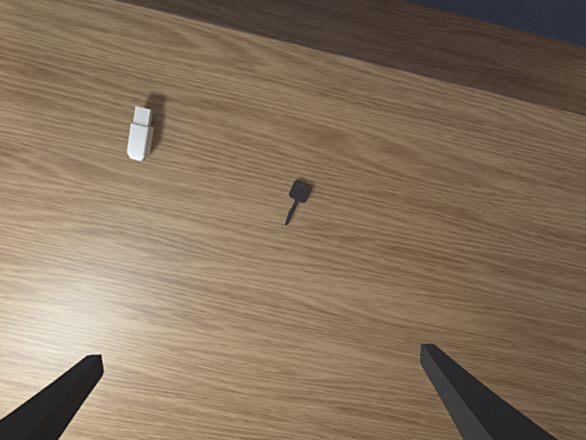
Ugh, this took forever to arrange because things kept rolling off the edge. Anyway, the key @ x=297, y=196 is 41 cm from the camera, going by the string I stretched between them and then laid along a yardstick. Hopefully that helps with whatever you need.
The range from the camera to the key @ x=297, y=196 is 41 cm.
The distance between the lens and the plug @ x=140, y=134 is 38.1 cm.
